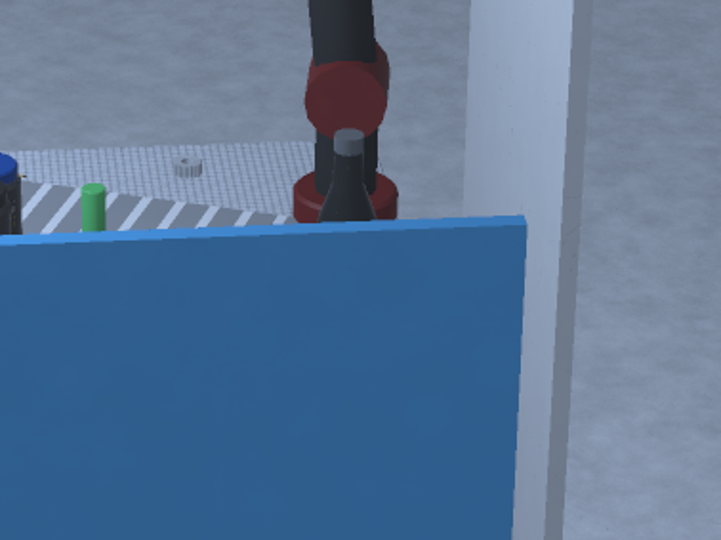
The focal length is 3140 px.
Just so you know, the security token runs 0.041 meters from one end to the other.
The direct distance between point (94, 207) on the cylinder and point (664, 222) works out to 1.9 meters.
